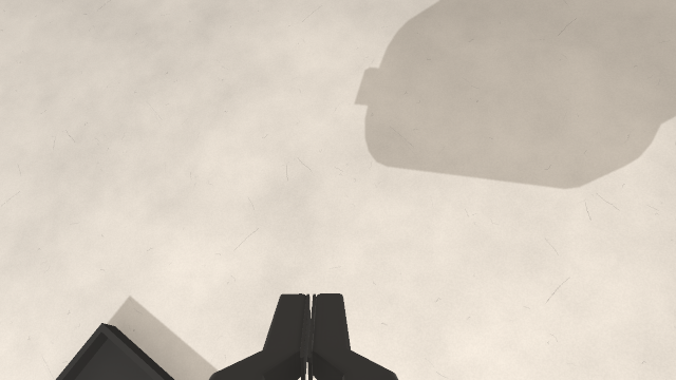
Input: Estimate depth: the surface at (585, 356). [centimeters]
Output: Around 20.7 centimetres.
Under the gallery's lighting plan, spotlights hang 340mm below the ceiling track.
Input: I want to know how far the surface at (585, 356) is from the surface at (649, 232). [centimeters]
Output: Just about 6.6 centimetres.
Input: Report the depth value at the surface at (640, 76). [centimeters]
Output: The surface at (640, 76) sits about 25.6 centimetres away.
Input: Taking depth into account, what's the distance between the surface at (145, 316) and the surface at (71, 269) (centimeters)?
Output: Somewhere around 5.4 centimetres.
